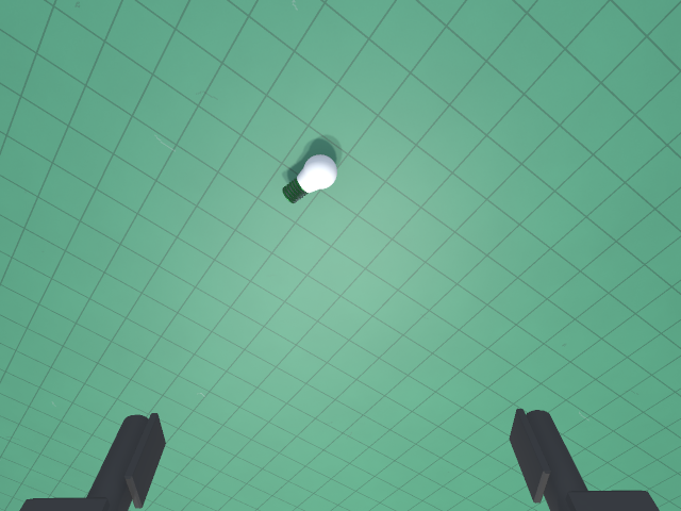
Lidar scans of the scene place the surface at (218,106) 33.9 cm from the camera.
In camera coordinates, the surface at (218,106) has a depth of 33.9 cm.
